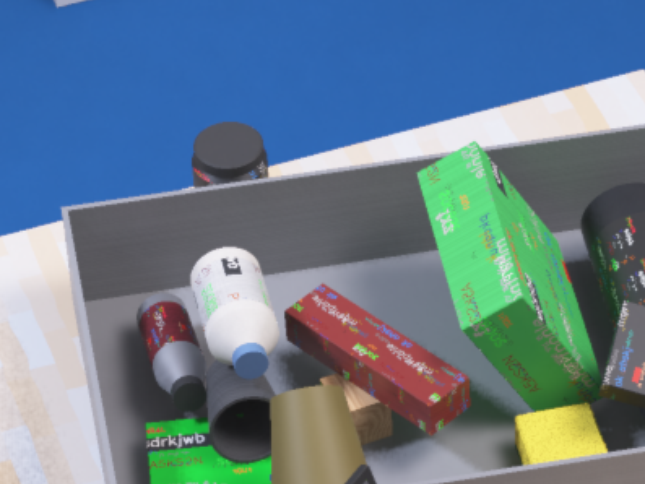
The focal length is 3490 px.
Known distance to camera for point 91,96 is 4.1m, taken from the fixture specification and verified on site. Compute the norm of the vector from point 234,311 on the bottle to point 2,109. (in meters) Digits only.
1.3
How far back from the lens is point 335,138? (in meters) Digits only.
4
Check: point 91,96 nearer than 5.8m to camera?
yes
